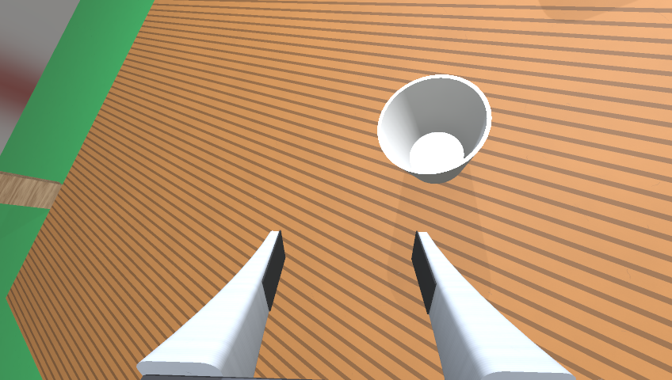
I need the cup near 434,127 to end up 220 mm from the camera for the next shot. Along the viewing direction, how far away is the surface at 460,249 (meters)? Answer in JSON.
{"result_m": 0.263}

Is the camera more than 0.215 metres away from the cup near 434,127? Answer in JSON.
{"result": true}

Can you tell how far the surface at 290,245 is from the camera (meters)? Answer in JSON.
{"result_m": 0.343}

